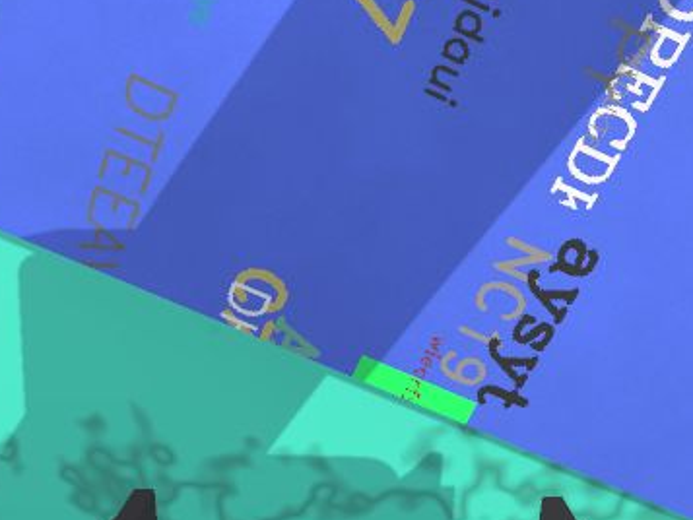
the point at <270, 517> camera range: 0.18 m.
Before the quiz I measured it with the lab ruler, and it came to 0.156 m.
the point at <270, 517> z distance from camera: 0.156 m.
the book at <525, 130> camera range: 0.106 m.
